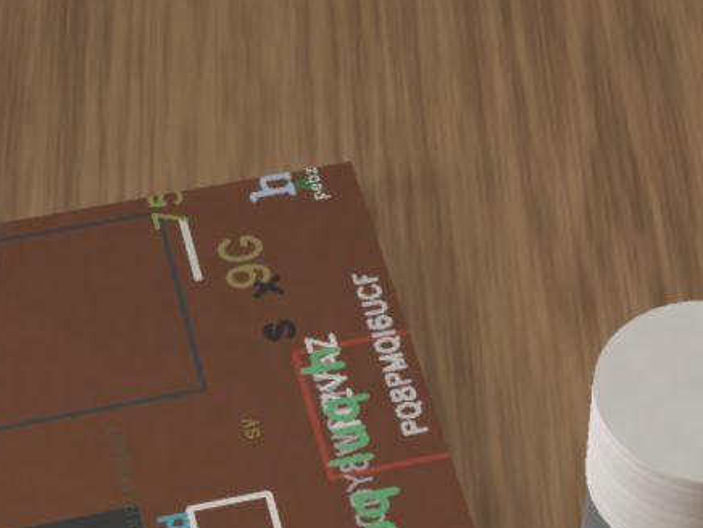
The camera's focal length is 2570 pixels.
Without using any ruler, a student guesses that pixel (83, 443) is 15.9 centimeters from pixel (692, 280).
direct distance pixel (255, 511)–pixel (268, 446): 1.9 centimeters
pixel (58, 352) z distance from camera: 61.7 centimeters
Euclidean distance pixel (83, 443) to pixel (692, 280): 16.1 centimeters
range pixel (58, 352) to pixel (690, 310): 31 centimeters
